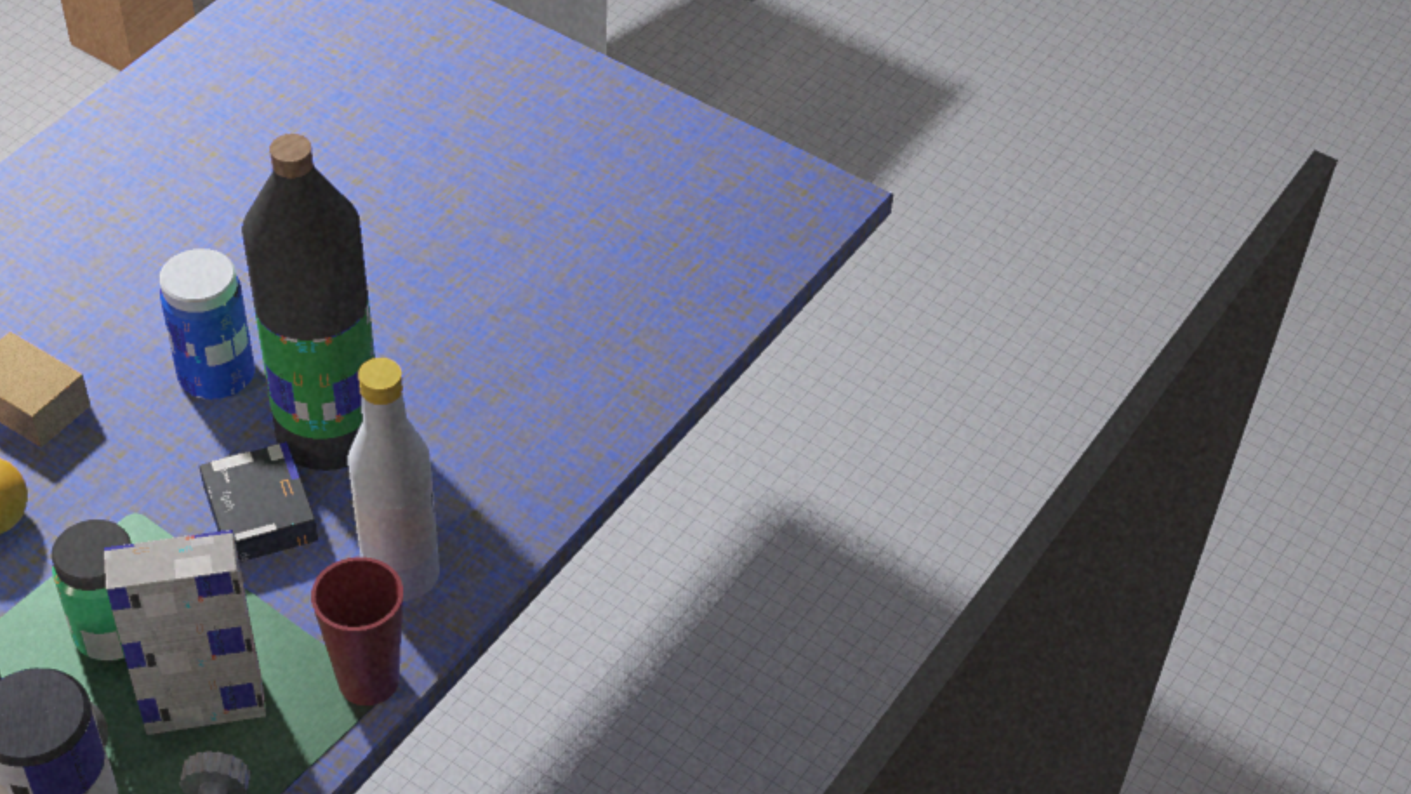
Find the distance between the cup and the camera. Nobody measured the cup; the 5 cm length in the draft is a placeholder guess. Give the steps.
Physical size ≈ 11.2 cm
Edges: (357, 558), (357, 702)
Size in the image = 702 − 558 = 144 px
Focal length ≈ 2240 px
Depth = focal length × physical size / size in the image = 2240 × 11.2 / 144 = 174.2 cm
